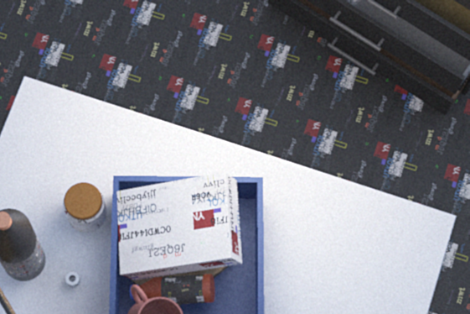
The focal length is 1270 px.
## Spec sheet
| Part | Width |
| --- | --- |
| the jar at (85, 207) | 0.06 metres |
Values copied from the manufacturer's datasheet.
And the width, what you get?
0.06 metres
